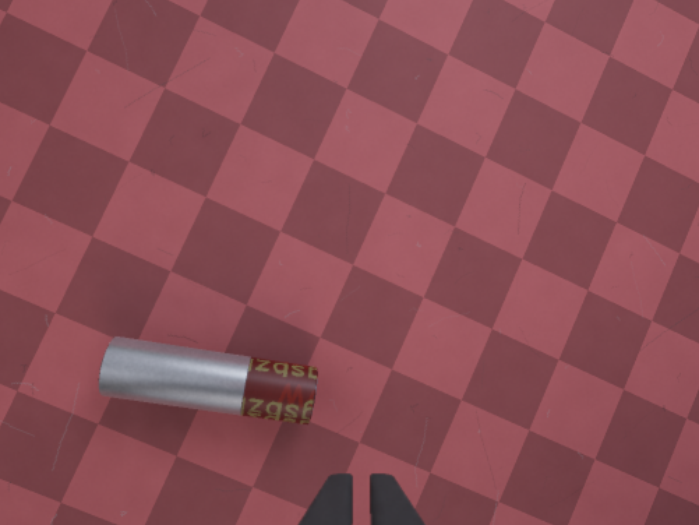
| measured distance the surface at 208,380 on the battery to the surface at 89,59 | 8.7 centimeters |
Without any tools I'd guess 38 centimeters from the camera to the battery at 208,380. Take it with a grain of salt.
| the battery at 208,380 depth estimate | 12.9 centimeters |
